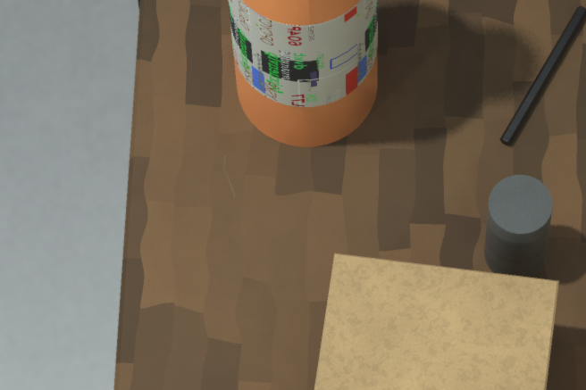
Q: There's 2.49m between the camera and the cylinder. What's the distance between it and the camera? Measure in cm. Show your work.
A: Distance: about 249.0 cm (from the question)
Answer: 249.0 cm
